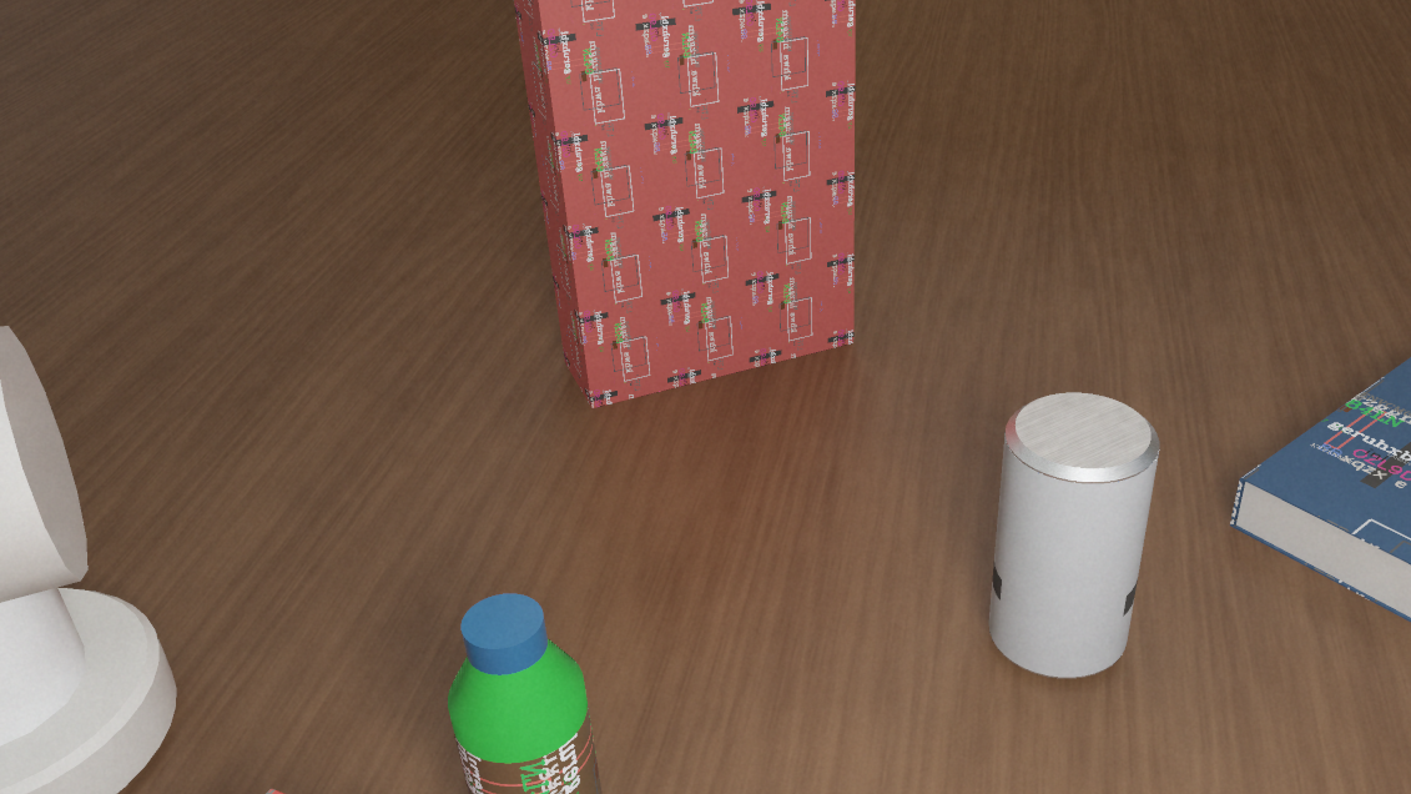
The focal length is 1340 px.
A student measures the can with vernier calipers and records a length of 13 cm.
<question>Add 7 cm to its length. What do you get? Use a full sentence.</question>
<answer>That would be 20 cm.</answer>
